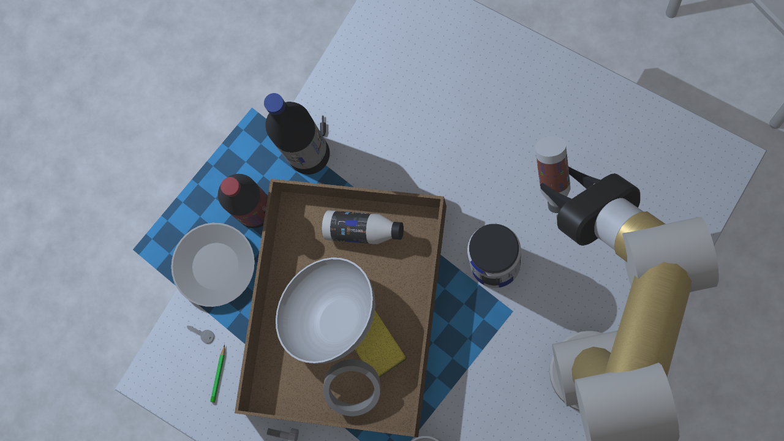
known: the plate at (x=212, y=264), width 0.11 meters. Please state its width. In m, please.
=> 0.11 meters wide.
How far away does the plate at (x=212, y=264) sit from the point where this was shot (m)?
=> The depth is 1.46 meters.
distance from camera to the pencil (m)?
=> 1.43 meters from the camera.
